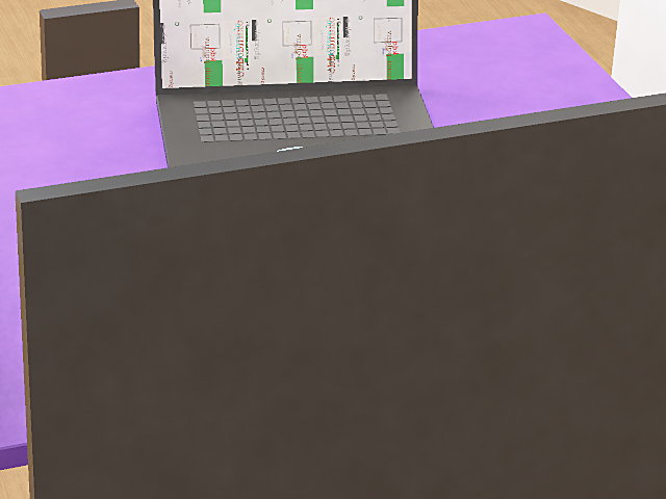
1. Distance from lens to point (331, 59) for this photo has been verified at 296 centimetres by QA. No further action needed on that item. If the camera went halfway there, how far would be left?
148 centimetres
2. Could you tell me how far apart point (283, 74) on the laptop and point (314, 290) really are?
111 centimetres
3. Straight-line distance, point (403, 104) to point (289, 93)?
16 centimetres
